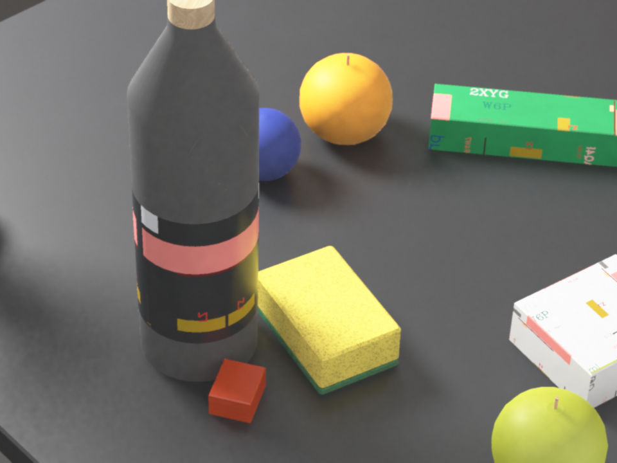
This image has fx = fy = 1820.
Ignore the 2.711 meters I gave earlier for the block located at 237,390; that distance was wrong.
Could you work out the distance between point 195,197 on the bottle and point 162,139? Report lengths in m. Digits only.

0.05

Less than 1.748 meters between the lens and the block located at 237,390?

Yes

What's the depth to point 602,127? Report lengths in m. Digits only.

1.505

